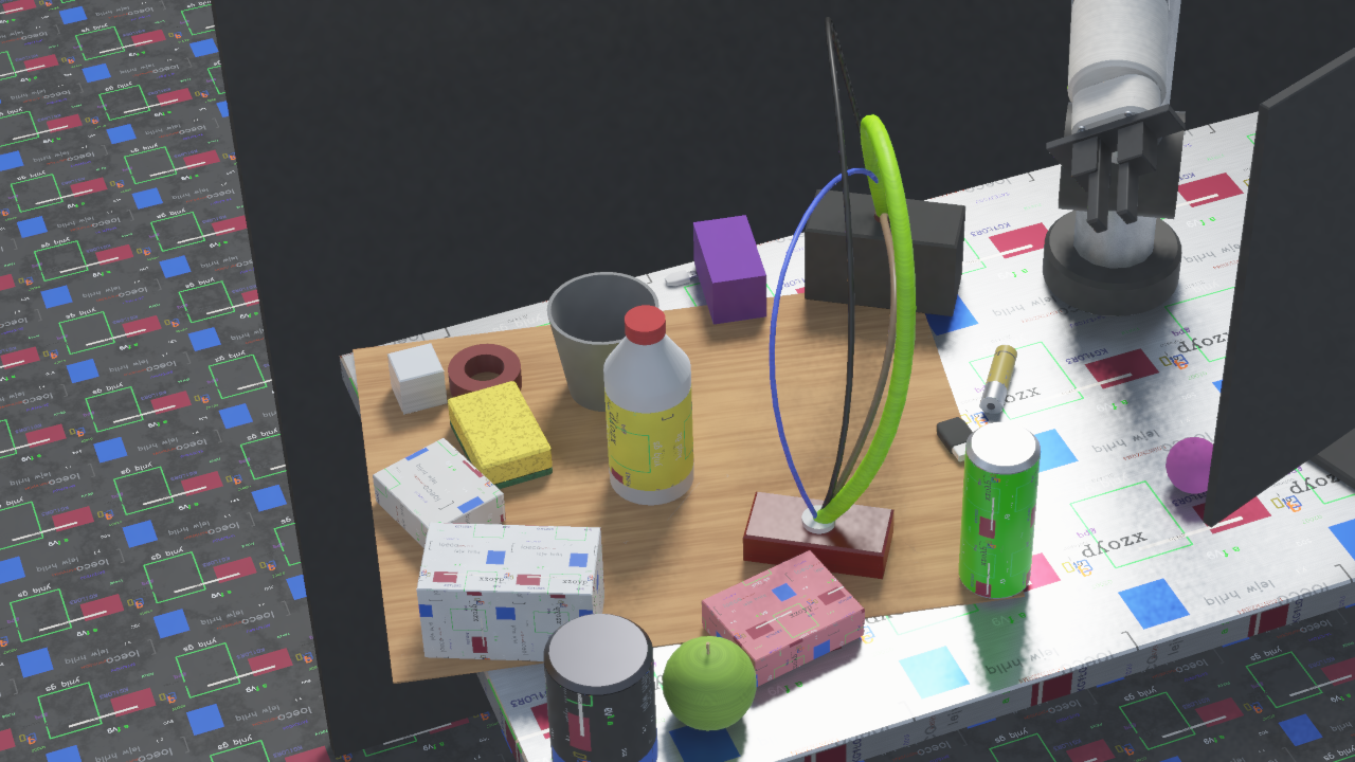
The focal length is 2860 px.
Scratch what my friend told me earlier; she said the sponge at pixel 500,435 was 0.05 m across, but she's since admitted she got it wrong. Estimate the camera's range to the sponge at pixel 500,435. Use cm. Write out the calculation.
Physical span ≈ 6.1 cm
Endpoints: (465, 454), (533, 419)
Span in the image = sqrt((533 - 465)^2 + (454 - 419)^2) = 76 px
Distance = focal length * physical span / span in the image = 2860 * 6.1 / 76 = 229.6 cm
